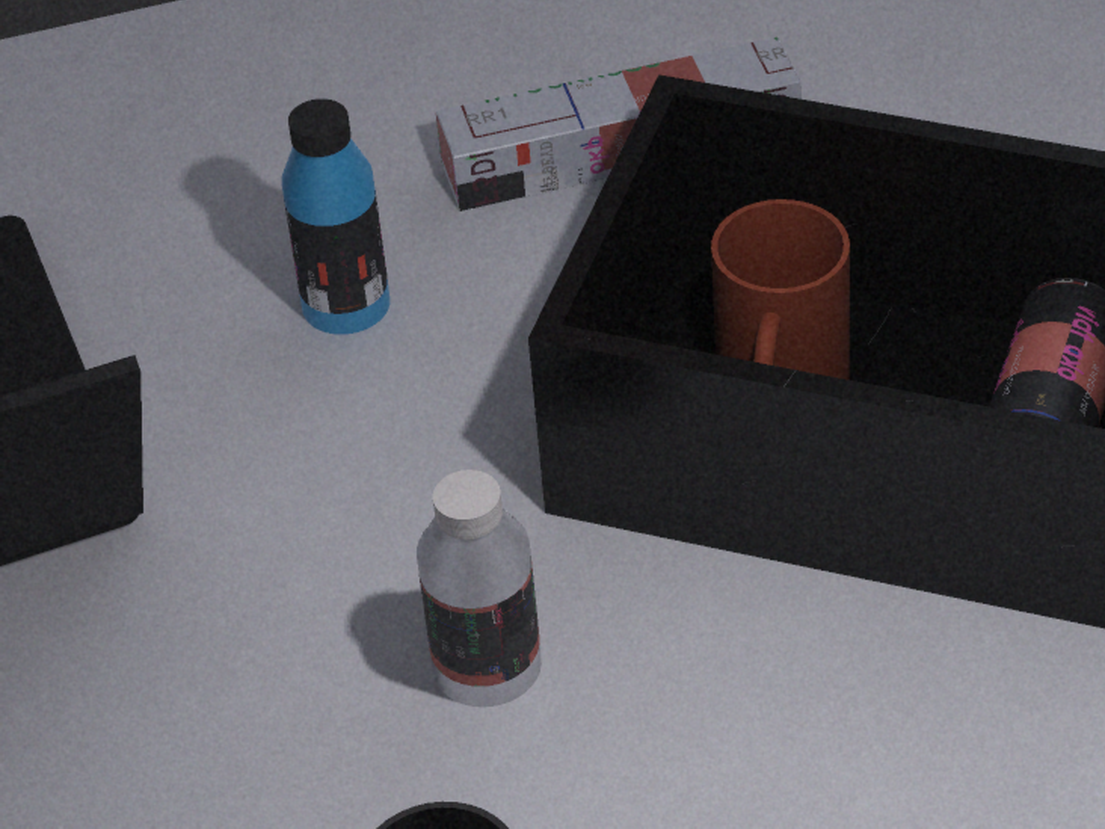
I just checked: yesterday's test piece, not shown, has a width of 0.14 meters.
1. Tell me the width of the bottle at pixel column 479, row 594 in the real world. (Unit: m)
0.05
